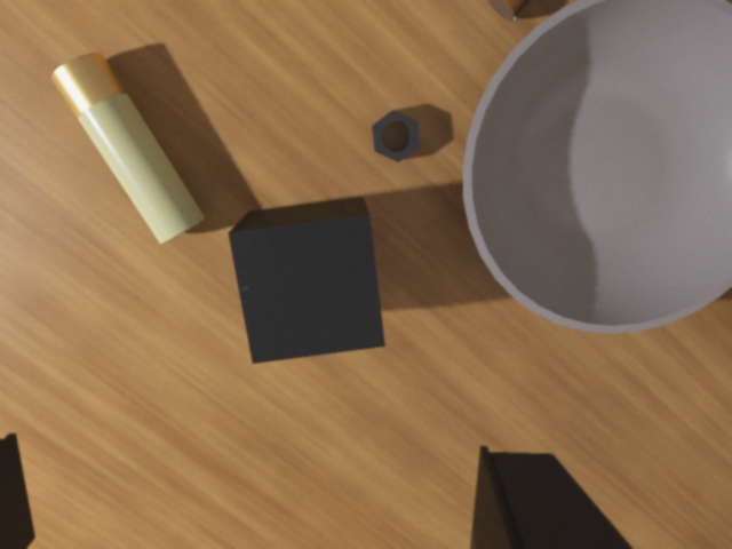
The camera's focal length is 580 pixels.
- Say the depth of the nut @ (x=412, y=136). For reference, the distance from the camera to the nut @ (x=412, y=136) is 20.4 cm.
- 20.4 cm
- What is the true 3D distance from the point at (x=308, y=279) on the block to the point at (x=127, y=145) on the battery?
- Roughly 7.6 cm
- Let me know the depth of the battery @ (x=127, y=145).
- Roughly 19.1 cm
